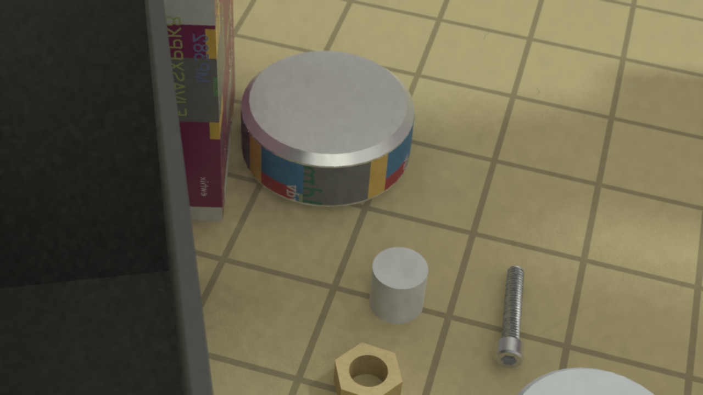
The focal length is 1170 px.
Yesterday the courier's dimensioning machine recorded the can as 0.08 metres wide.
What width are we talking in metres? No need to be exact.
0.08 metres.
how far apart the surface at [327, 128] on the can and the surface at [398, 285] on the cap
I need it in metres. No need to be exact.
0.09 metres.
